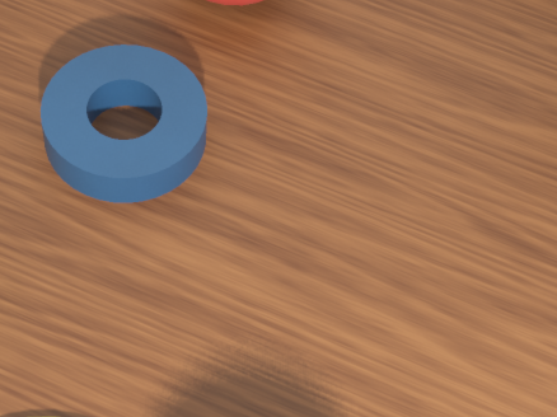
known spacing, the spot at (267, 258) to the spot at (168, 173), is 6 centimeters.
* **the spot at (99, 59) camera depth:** 62.6 centimeters
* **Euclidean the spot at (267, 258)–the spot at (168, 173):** 6 centimeters
